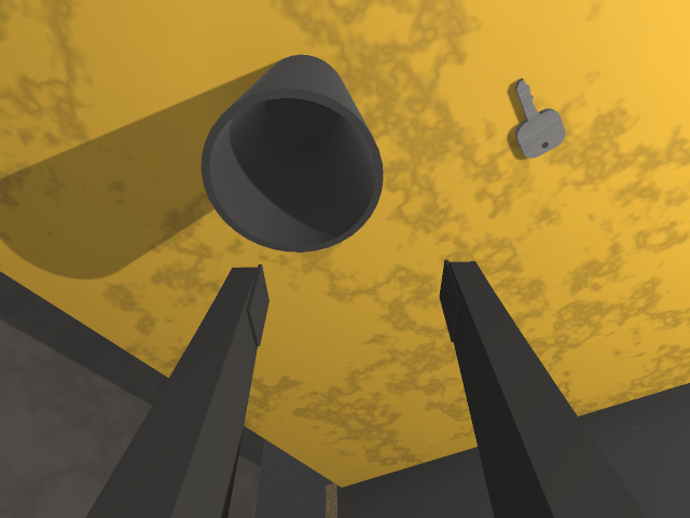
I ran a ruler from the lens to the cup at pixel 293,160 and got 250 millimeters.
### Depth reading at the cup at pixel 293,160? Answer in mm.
No need to estimate: it's 250 millimeters.

